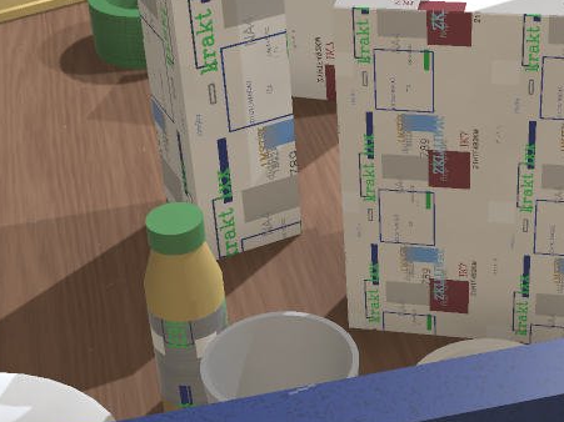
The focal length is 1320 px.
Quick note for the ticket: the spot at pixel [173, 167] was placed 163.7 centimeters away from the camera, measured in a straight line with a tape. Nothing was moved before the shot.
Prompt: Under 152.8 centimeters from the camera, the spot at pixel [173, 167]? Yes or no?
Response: No.

